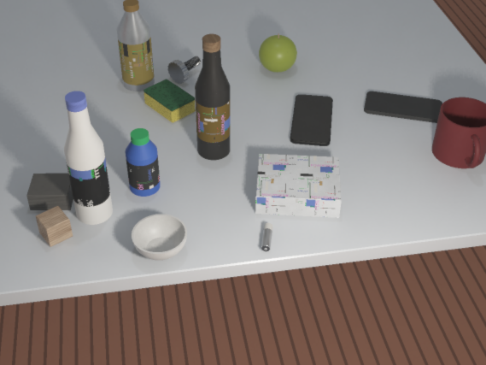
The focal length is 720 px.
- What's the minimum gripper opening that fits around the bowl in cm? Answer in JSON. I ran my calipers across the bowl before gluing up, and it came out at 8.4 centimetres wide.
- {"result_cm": 8.4}
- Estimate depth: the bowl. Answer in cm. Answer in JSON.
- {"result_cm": 114.3}
